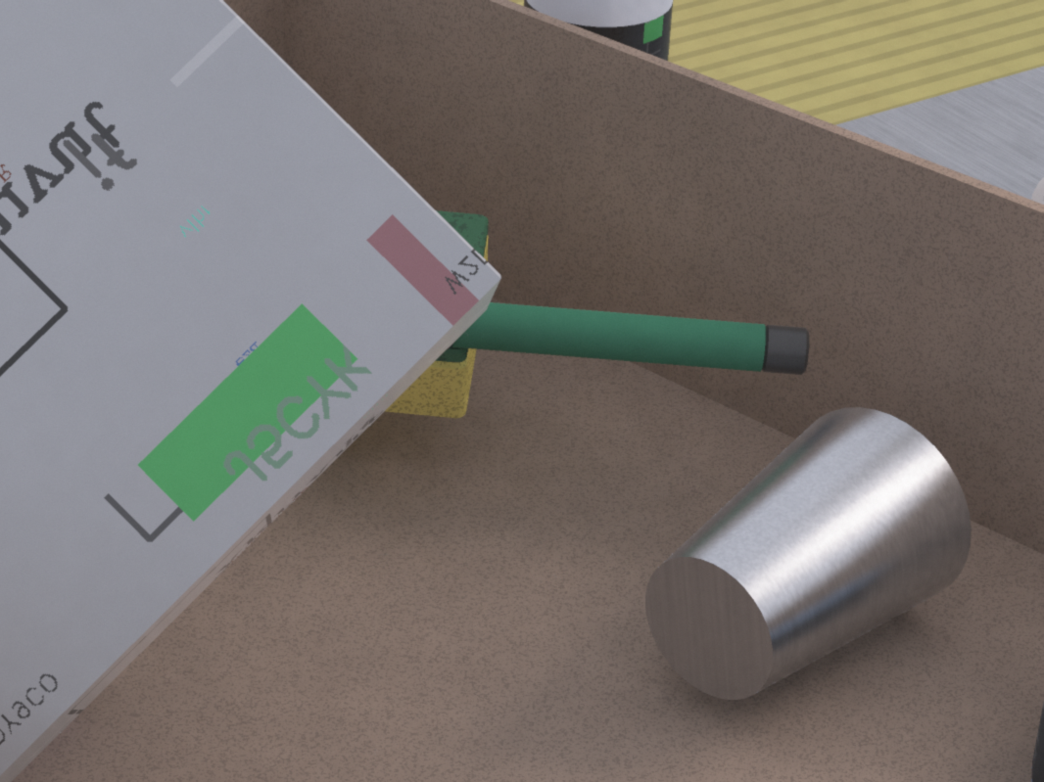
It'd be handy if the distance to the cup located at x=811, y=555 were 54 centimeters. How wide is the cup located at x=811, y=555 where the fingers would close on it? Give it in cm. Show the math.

Distance from the camera ≈ 78.9 cm
Edges: (759, 474), (850, 641)
Apparent size = √((850 - 759)² + (641 - 474)²) = 190 px
Focal length ≈ 2680 px
True size = distance from the camera × apparent size / focal length = 78.9 × 190 / 2680 = 5.6 cm
